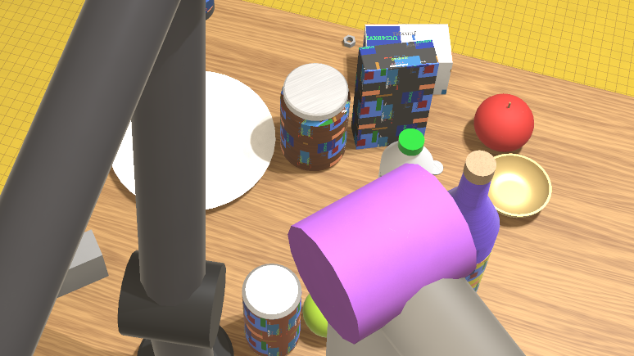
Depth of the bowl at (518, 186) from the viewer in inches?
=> about 52 inches
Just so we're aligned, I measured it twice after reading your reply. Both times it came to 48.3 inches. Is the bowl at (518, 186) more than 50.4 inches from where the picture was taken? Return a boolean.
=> false
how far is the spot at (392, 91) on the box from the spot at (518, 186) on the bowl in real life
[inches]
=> about 8.1 inches
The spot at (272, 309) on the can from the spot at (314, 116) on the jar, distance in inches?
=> about 9.3 inches
